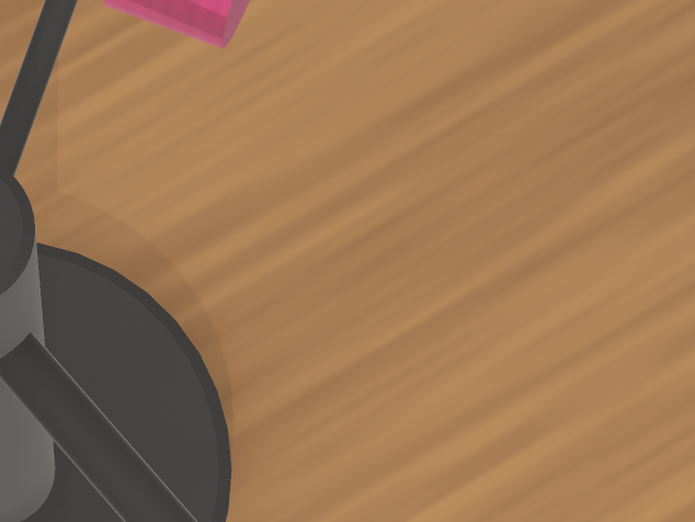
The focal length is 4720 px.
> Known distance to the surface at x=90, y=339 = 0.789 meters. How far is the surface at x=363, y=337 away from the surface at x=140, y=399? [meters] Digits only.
0.041
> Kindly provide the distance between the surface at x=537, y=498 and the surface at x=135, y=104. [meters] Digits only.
0.096
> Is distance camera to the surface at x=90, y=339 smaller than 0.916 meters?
Yep.
